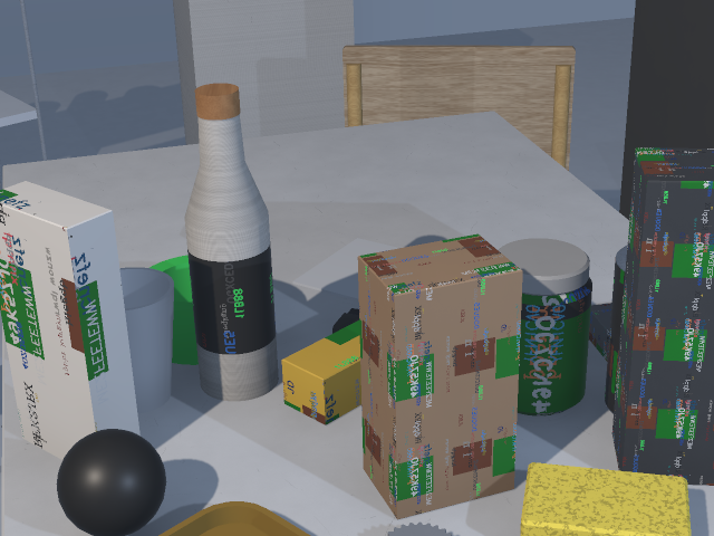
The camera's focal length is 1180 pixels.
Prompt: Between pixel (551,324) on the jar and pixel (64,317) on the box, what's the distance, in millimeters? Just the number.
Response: 326

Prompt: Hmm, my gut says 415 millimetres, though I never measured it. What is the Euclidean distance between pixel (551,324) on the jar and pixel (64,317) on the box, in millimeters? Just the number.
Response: 326

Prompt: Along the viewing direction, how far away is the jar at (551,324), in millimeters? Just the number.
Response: 812

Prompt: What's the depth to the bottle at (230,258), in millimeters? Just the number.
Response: 828

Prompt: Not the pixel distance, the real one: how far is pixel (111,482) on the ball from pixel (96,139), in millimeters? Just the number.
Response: 3757

